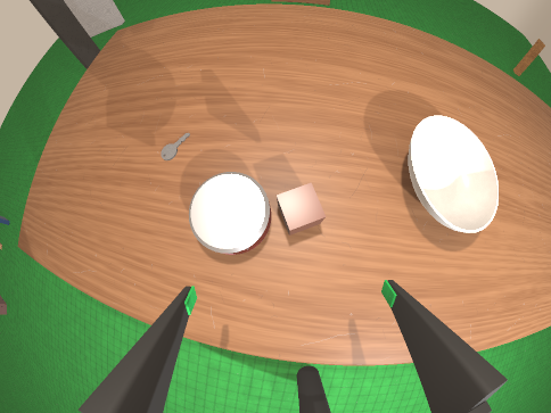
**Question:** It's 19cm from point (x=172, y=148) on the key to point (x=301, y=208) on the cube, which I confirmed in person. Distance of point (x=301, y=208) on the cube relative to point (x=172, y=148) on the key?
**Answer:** 19cm

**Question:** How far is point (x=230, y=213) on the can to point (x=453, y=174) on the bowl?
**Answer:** 29.6cm

